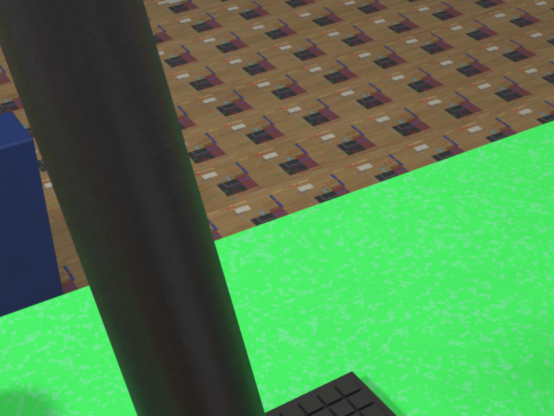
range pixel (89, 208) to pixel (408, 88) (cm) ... 256
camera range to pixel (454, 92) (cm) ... 288
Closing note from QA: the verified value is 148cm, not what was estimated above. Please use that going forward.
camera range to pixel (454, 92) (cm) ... 148
